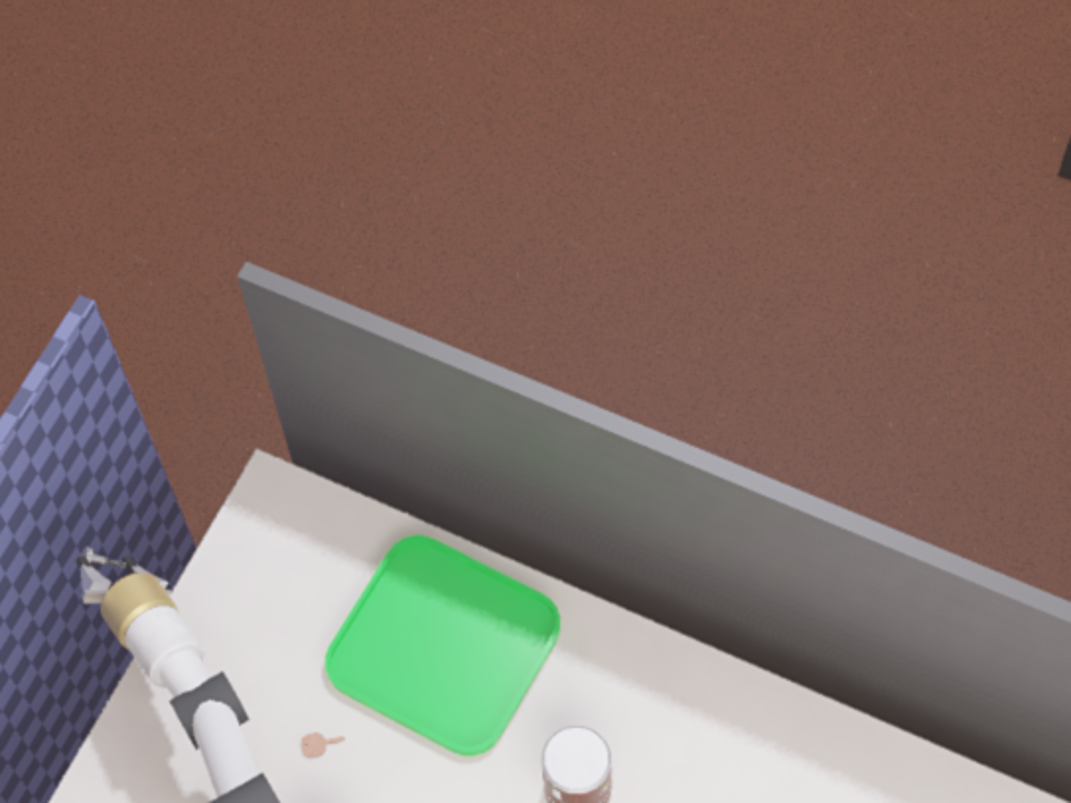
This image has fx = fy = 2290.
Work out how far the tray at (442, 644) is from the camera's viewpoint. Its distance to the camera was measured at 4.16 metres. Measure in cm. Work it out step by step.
Depth = 416.0 cm, as given
There's nothing to calculate: the depth is 416.0 cm.
